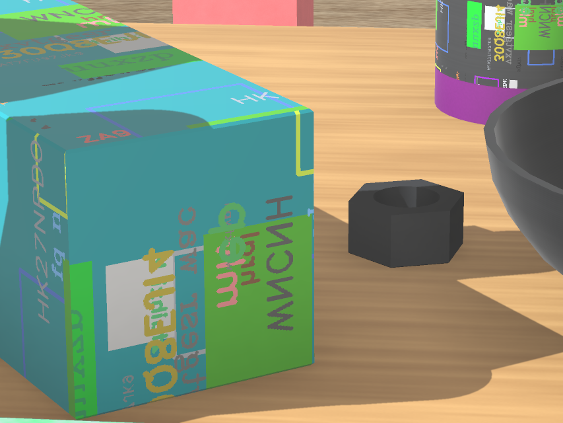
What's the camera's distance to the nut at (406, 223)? Close to 66.7 centimeters.
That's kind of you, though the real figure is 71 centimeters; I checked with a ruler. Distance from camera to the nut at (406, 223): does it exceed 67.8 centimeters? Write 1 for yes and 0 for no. 1
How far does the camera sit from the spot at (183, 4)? 279.8 centimeters from the camera.
